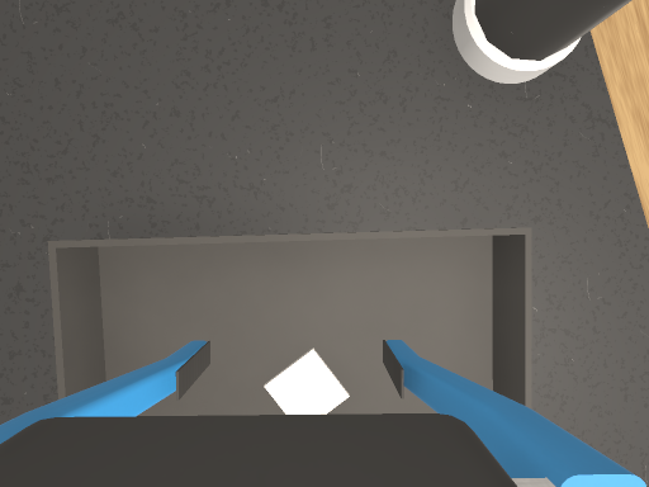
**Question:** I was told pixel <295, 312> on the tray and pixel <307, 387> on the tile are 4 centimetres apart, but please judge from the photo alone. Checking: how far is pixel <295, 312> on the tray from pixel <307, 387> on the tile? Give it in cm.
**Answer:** 6 centimetres.

